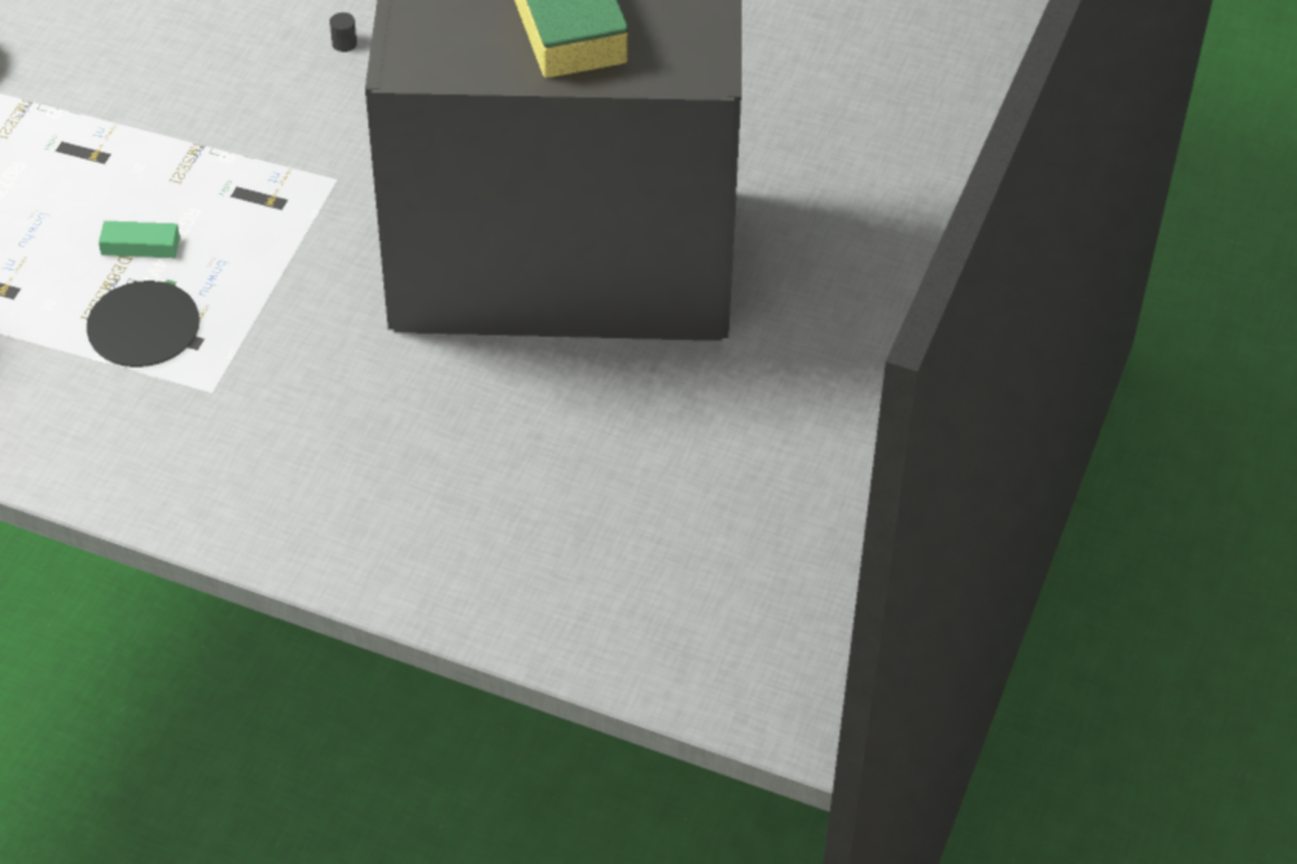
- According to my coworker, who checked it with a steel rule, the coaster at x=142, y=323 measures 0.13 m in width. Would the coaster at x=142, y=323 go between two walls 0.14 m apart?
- yep
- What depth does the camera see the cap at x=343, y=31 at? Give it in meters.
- 3.33 m
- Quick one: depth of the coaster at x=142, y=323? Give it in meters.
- 3.05 m
